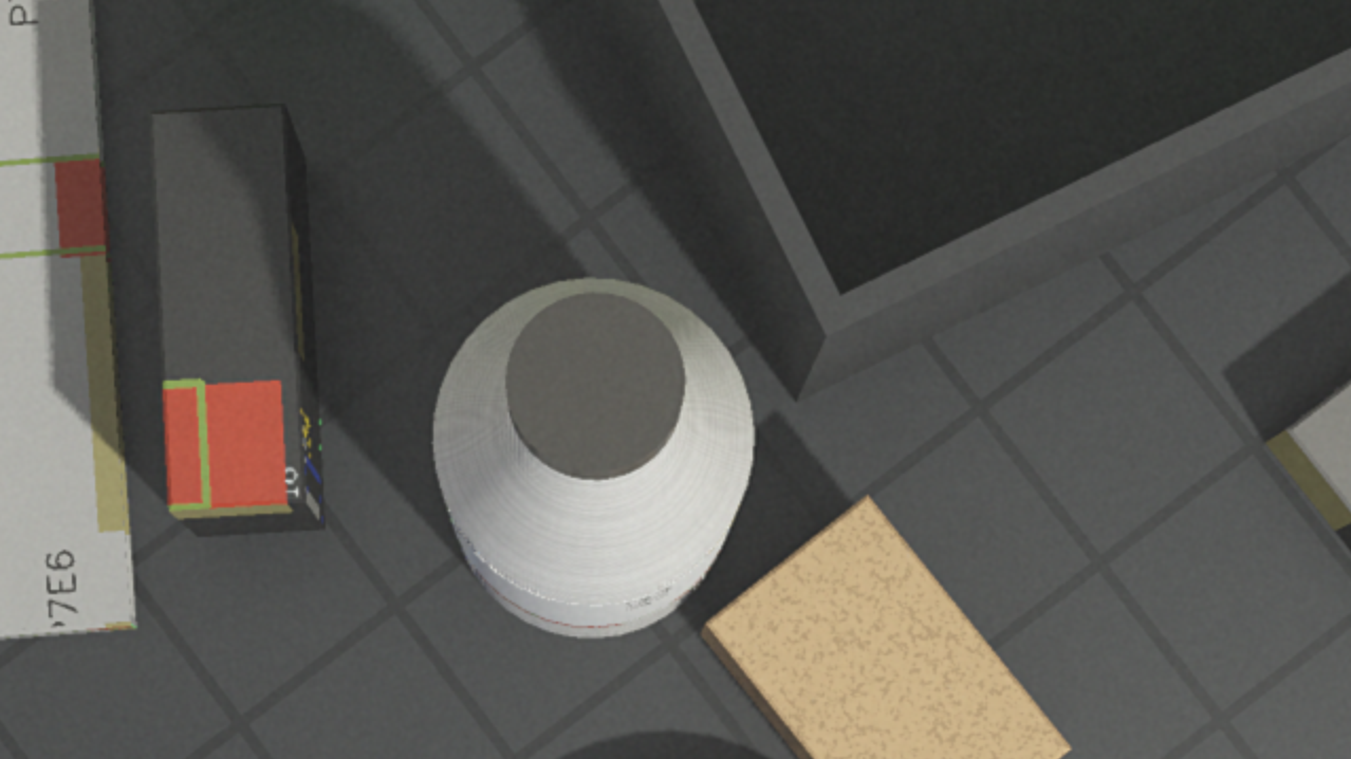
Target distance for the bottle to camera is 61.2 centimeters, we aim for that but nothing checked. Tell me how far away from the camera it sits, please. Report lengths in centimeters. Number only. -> 74
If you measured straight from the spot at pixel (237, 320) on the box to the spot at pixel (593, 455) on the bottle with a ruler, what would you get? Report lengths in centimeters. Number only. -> 18
